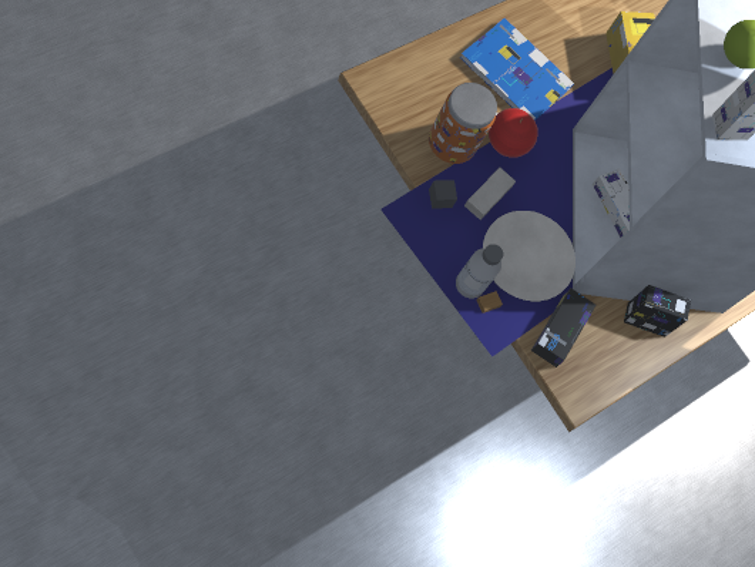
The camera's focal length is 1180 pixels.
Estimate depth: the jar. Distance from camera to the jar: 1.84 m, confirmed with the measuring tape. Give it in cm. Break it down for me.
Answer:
Distance from the camera ~ 184.0 cm (from the question)
No estimate is needed, so the answer is 184.0 cm.
